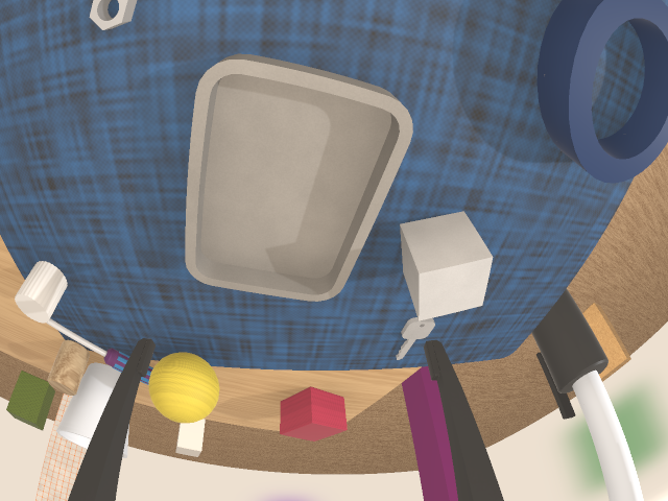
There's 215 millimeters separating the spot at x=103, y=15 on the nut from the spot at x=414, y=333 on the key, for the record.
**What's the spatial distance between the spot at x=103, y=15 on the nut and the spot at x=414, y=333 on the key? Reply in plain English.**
The distance from the spot at x=103, y=15 on the nut to the spot at x=414, y=333 on the key is 215 millimeters.

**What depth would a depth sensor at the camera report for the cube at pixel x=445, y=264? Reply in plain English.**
Measured from the camera, the cube at pixel x=445, y=264 is 118 millimeters away.

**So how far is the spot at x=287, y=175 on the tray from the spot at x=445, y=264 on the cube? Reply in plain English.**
A straight line from the spot at x=287, y=175 on the tray to the spot at x=445, y=264 on the cube would be 67 millimeters long.

